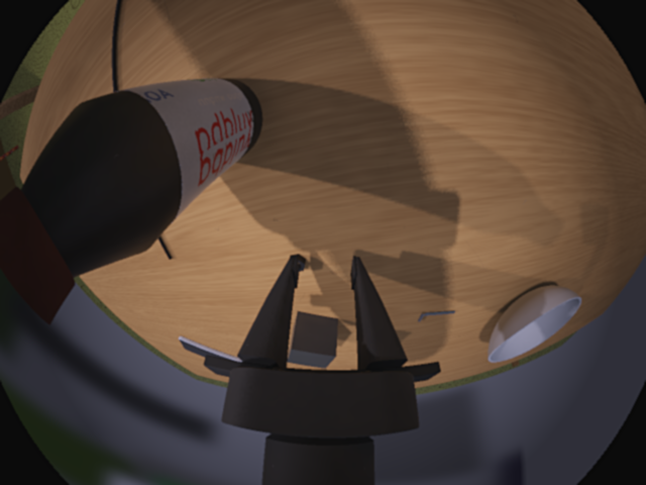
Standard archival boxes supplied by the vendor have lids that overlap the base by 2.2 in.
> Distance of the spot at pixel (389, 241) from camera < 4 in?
No
